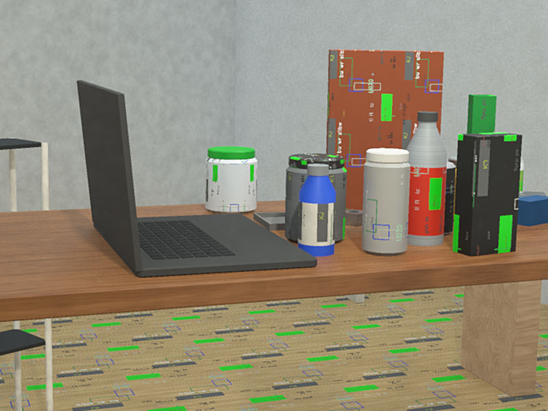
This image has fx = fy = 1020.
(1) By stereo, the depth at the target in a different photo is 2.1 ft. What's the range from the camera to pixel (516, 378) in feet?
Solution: Roughly 11.5 ft.
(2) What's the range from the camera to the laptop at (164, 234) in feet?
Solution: Roughly 4.8 ft.
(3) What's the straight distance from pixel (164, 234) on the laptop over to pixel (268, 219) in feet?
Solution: Roughly 0.8 ft.
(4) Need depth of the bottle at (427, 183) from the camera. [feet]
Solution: Roughly 4.8 ft.
